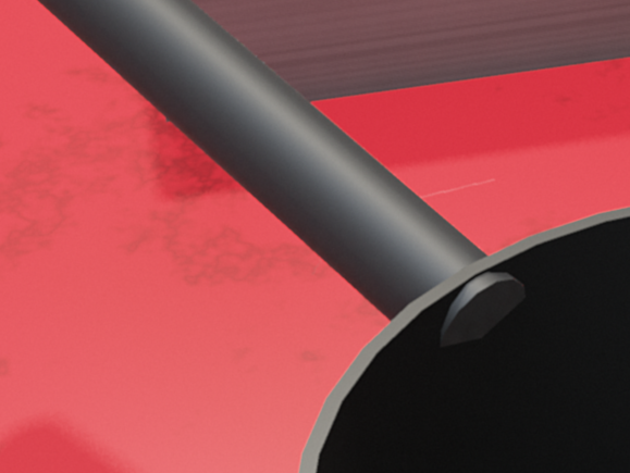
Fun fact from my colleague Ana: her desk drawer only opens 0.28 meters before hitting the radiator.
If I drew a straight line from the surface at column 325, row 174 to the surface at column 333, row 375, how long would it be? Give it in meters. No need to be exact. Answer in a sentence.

Going straight from the surface at column 325, row 174 to the surface at column 333, row 375 covers 0.12 meters.

